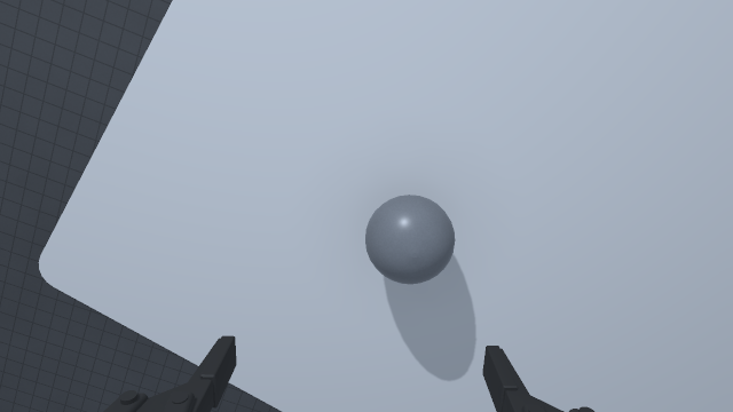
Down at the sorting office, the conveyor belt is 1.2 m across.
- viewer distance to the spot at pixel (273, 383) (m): 0.244
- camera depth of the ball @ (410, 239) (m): 0.182
